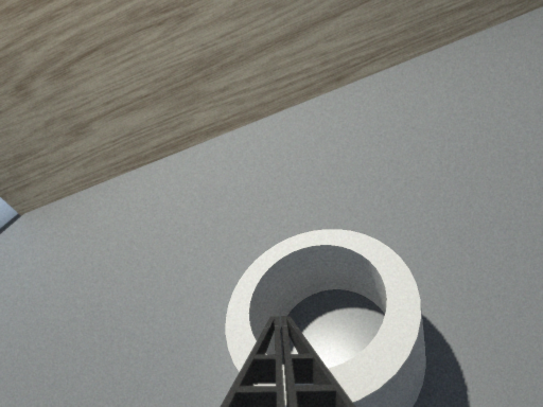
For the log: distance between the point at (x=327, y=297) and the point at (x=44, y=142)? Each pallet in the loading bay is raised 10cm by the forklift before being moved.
70.5cm.
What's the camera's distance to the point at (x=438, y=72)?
46.7cm.
